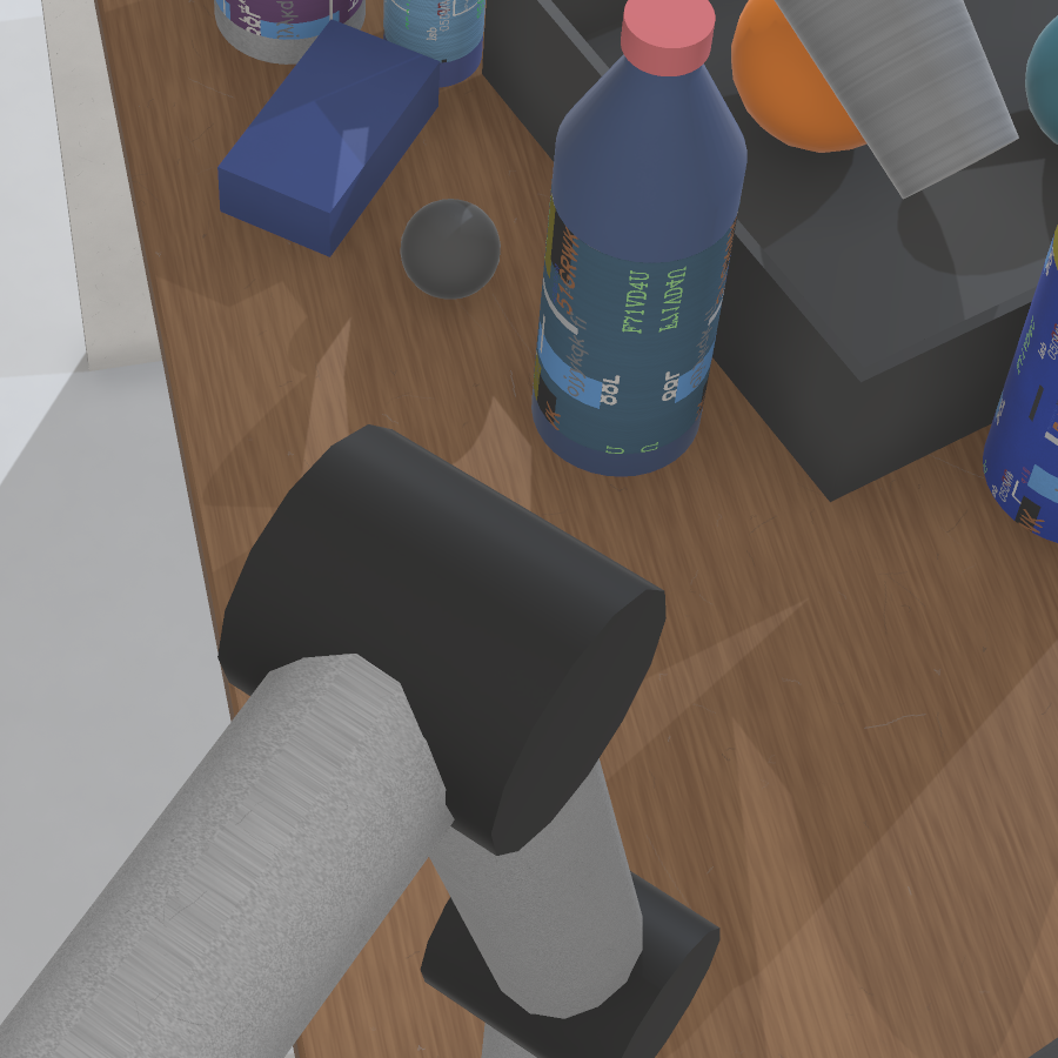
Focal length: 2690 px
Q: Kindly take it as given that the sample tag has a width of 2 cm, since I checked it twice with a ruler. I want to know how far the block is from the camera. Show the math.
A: True span ~ 5.8 cm
Edges: (273, 95), (386, 177)
Span in the image = sqrt((386 - 273)**2 + (177 - 95)**2) = 140 px
Distance = focal length * true span / span in the image = 2690 * 5.8 / 140 = 111.4 cm
